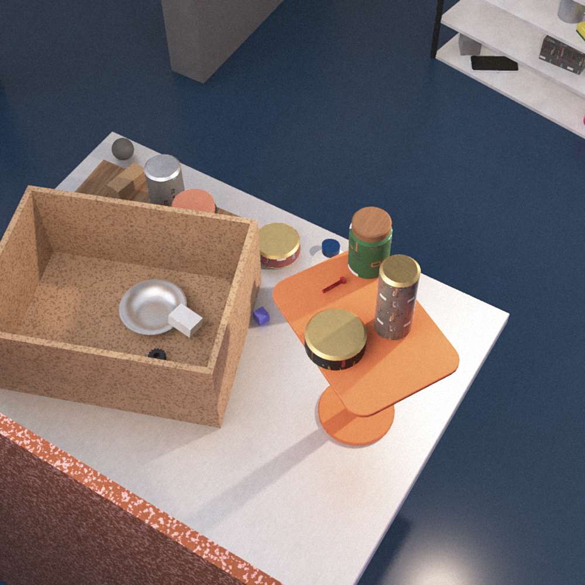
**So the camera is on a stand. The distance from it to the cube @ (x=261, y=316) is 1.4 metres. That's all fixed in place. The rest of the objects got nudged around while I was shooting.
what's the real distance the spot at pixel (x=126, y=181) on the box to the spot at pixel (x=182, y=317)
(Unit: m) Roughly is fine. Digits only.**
0.3

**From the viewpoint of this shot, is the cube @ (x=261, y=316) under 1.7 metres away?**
yes

